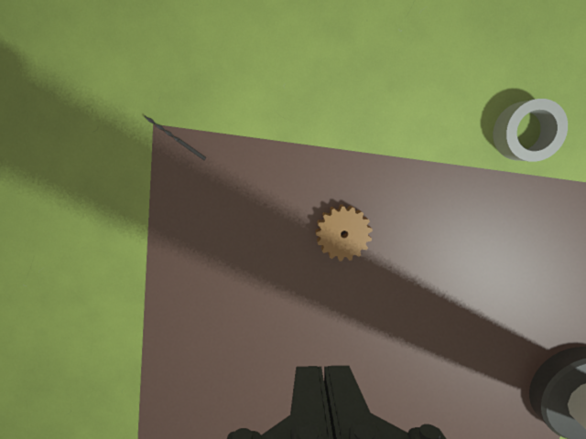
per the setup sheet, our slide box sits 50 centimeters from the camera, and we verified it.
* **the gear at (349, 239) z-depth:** 30.4 centimeters
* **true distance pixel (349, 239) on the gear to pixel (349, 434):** 22.6 centimeters
